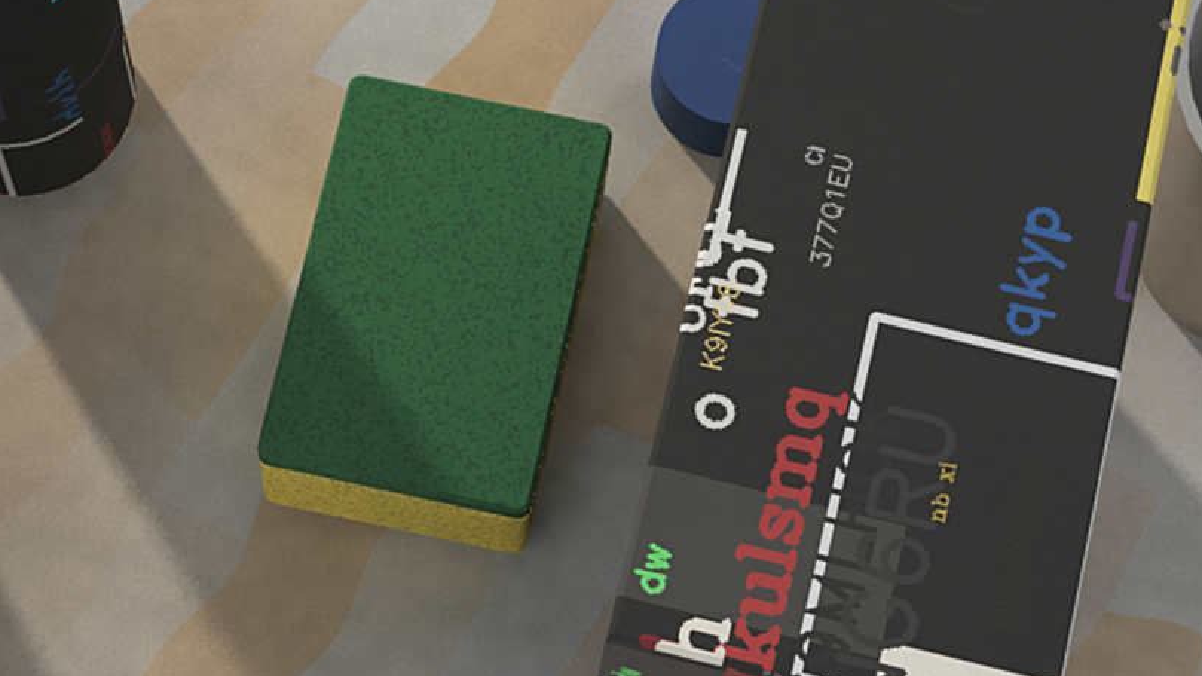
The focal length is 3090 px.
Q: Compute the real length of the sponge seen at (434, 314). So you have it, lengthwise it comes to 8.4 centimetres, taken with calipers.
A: 8.4 centimetres
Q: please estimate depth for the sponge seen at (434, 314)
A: Approx. 57.9 centimetres
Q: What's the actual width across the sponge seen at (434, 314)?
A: Approx. 5.2 centimetres
